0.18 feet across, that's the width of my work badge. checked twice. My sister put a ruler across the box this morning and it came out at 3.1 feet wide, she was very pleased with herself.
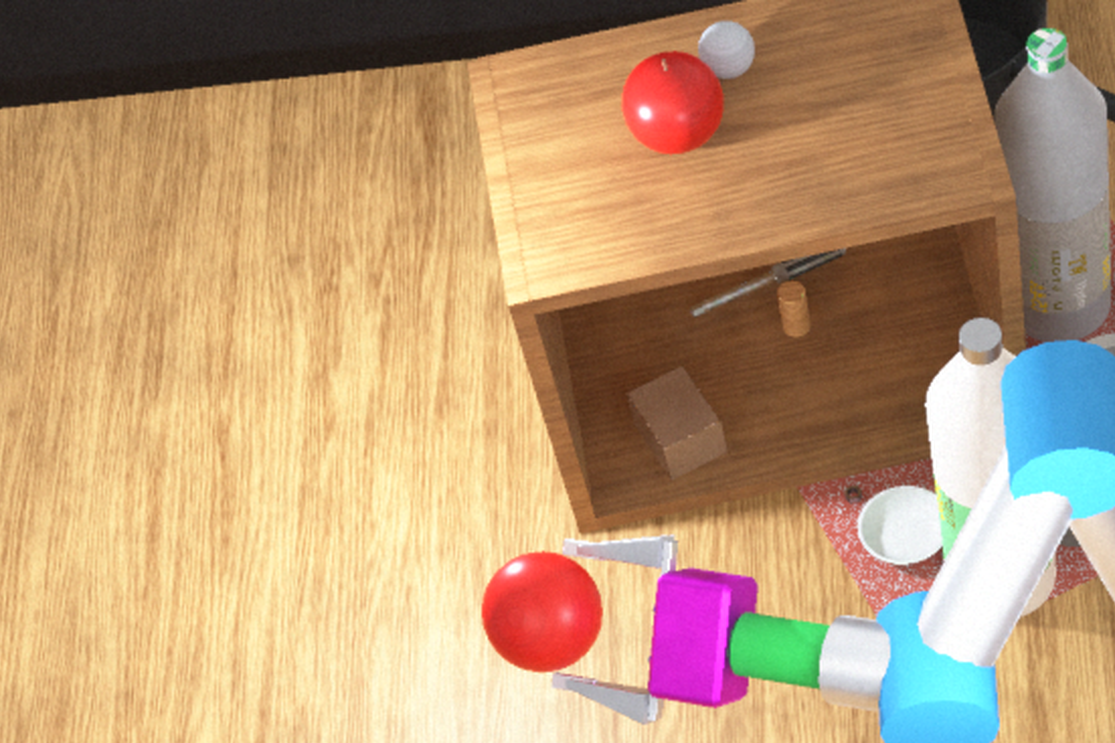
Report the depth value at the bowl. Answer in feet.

7.6 feet or so.

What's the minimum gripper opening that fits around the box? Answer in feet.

About 0.2 feet, going by the photo. Is 3.1 feet a typo?

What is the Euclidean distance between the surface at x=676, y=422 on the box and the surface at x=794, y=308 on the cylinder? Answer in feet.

I get 0.5 feet.

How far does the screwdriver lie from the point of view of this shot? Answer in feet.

That's 8 feet.

